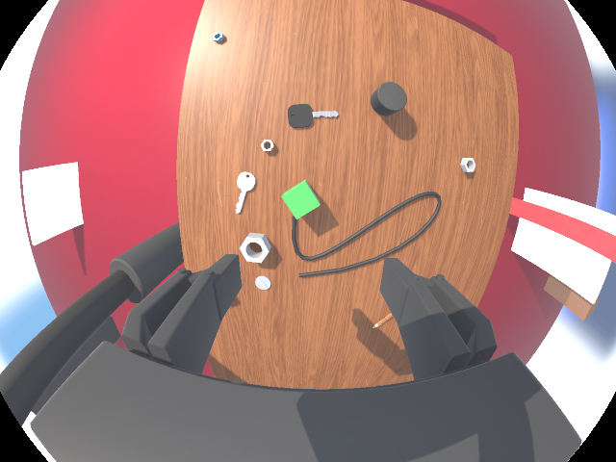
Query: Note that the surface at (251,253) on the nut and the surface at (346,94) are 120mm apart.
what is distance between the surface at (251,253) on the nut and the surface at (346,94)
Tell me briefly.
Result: Using the given value, 120mm.
